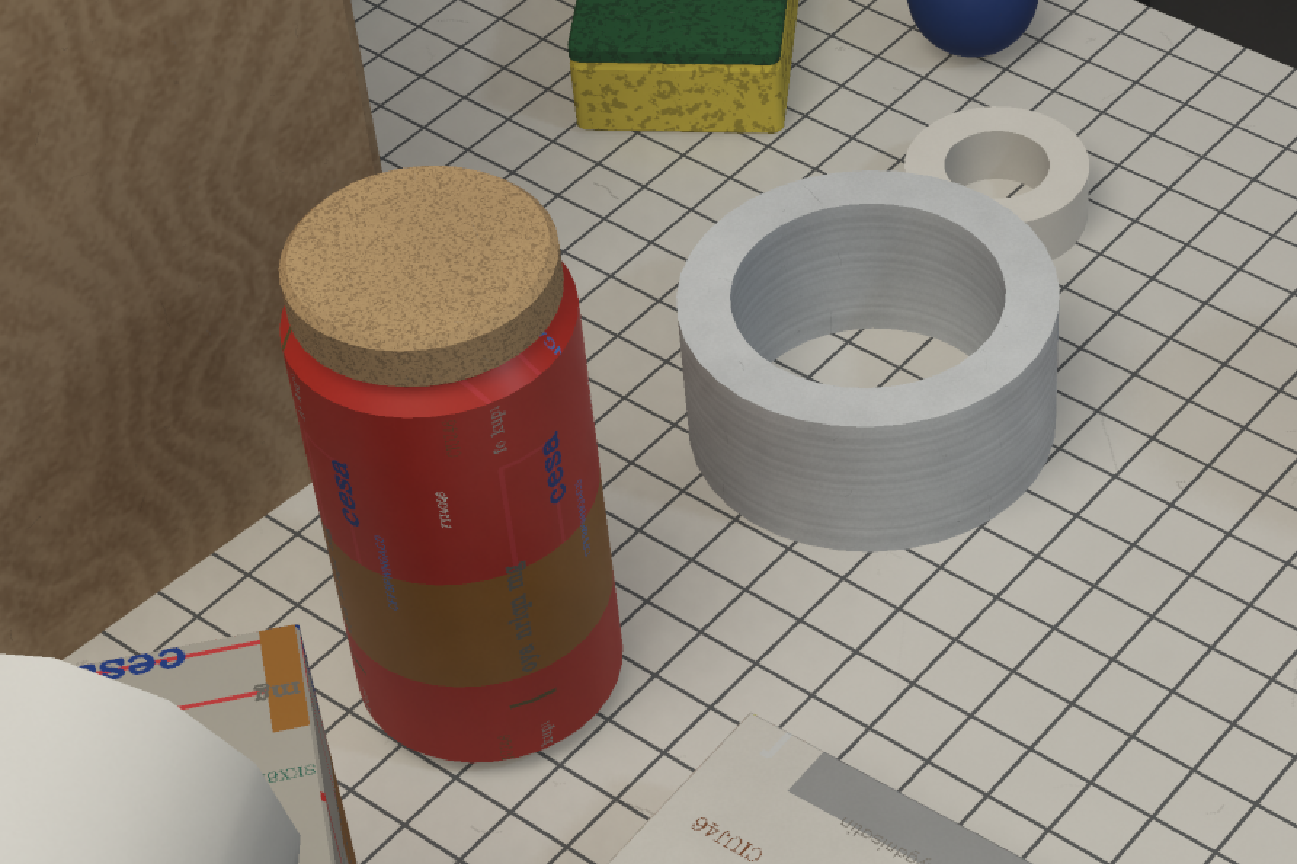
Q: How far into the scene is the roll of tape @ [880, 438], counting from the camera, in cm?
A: About 79.5 cm.
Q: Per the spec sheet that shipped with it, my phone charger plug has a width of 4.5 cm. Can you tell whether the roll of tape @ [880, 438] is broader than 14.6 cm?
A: No
